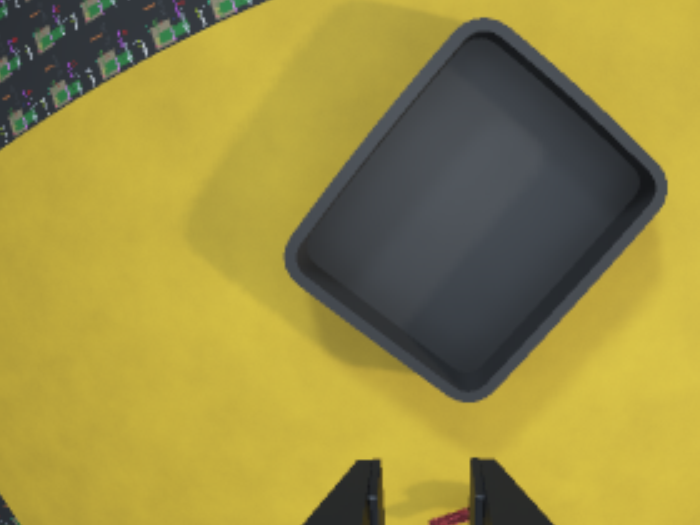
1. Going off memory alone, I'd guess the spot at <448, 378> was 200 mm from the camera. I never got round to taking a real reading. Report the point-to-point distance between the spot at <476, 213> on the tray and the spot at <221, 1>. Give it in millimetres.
1084 mm
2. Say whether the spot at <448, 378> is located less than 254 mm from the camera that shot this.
Nope
